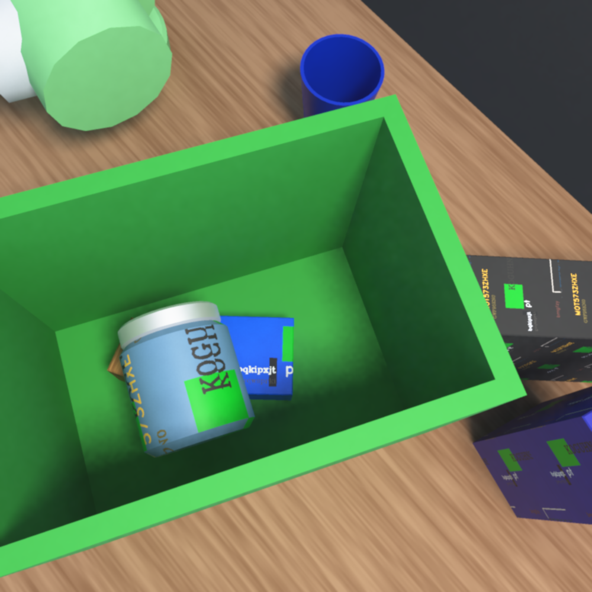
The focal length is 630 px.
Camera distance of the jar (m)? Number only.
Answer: 0.426
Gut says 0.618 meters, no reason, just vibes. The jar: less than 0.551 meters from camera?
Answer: yes
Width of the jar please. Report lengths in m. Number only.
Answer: 0.08
